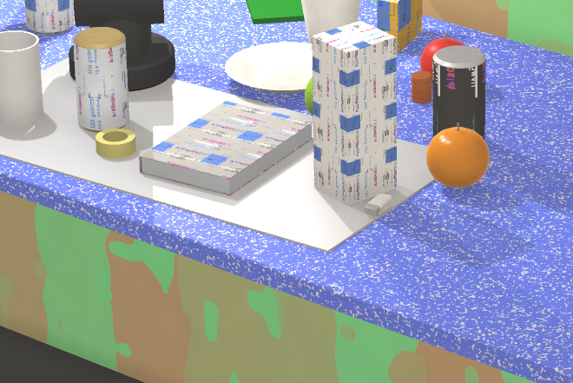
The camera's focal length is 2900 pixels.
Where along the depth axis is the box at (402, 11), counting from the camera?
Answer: approx. 3.93 m
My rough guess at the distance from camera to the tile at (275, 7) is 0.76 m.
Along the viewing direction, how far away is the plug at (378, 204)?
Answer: approx. 3.48 m
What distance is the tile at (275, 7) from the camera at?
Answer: approx. 4.08 m
